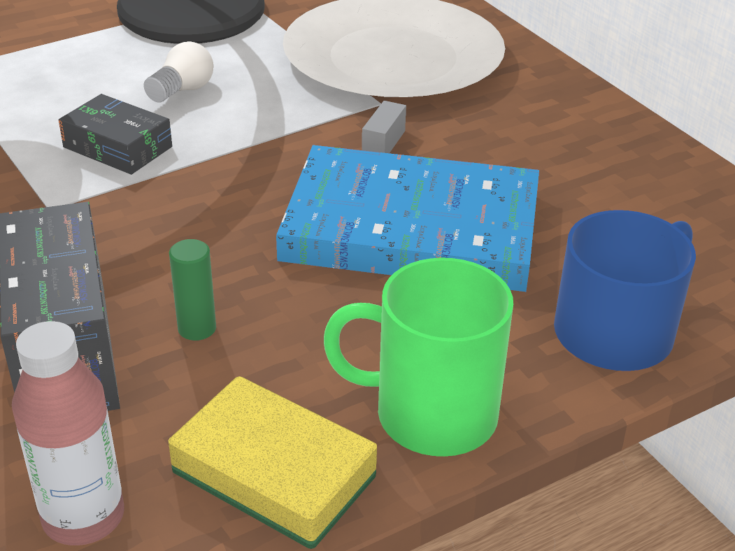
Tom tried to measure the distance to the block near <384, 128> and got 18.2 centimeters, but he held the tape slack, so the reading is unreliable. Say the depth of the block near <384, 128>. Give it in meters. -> 0.971
